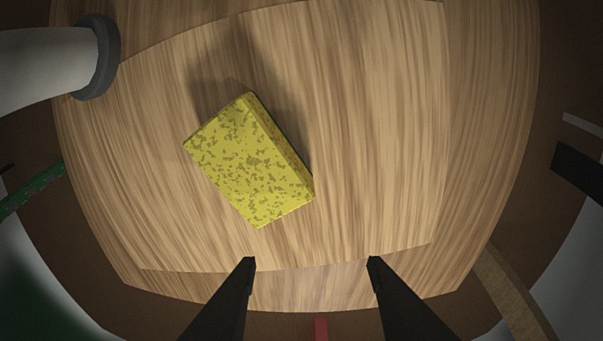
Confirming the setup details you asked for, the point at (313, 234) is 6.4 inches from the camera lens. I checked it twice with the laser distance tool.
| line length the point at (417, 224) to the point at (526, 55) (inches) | 7.1 |
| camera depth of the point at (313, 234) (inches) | 6.4 |
